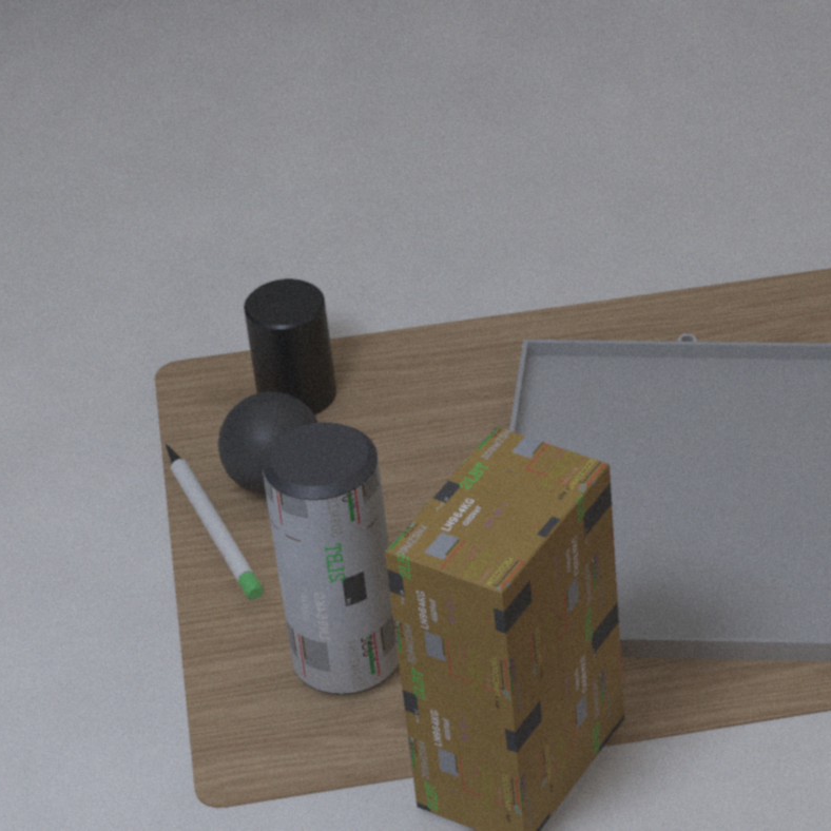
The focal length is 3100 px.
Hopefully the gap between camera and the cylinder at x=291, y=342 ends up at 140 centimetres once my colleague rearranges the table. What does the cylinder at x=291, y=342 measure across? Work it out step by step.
Distance ≈ 162.5 cm
Opposite edges: (251, 353), (329, 342)
Span in pixels = sqrt((329 - 251)^2 + (353 - 342)^2) = 79 px
Actual span = distance * span in pixels / focal length = 162.5 * 79 / 3100 = 4.1 cm
